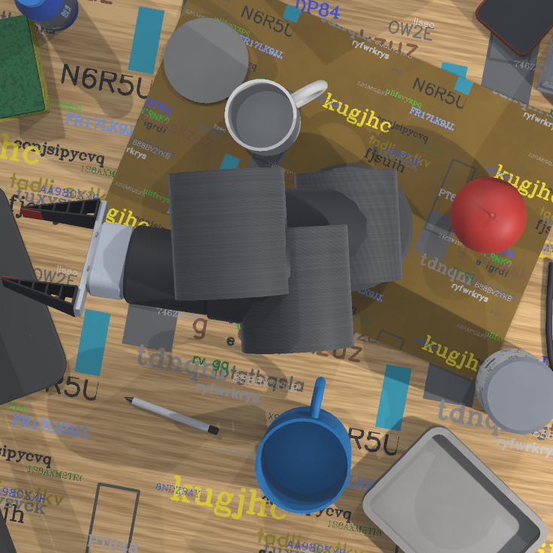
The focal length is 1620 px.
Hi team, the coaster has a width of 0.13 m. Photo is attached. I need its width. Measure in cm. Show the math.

Real span ≈ 13.0 cm (given)
So the width is 13.0 cm.
